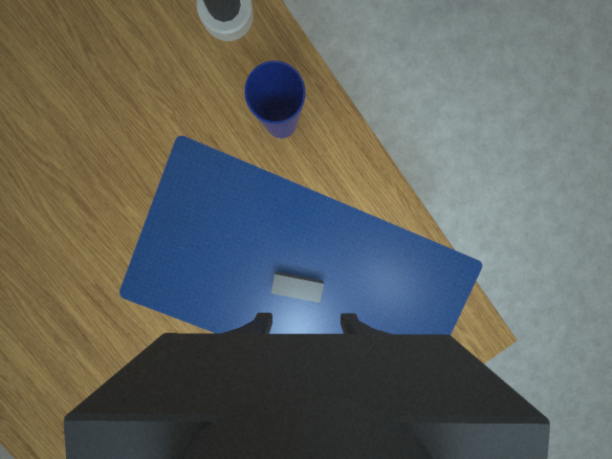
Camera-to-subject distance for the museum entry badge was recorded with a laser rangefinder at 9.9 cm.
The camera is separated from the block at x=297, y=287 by 42.9 cm.
